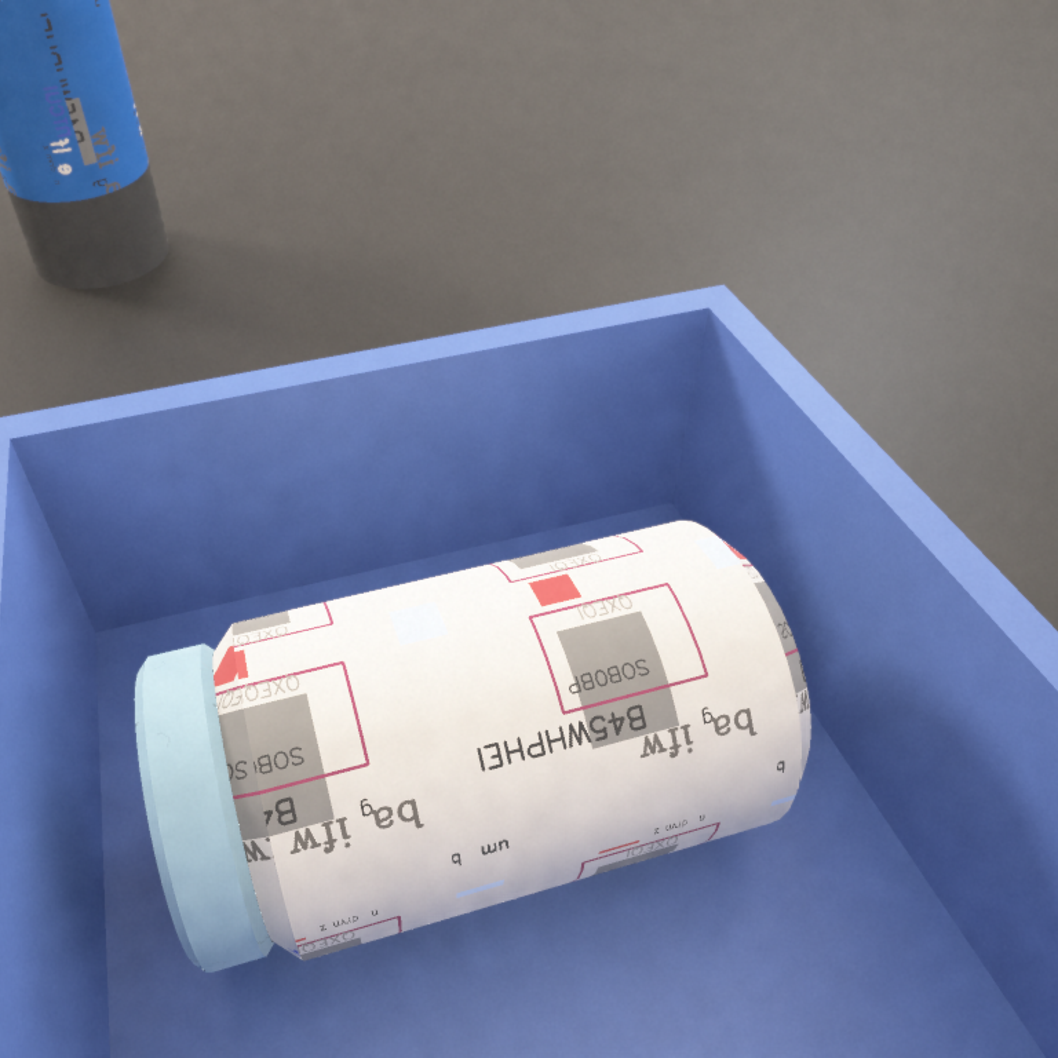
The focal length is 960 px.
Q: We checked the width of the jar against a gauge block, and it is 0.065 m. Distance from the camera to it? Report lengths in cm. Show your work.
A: True size ≈ 6.5 cm (your figure)
Edges: (436, 577), (510, 898)
Apparent size = √((510 - 436)² + (898 - 577)²) = 329 px
Depth = focal length × true size / apparent size = 960 × 6.5 / 329 = 19.0 cm
